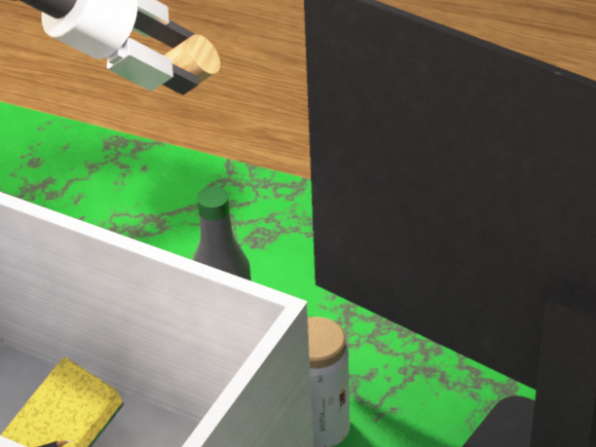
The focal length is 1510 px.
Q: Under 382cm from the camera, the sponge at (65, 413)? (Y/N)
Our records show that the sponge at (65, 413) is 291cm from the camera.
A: Y
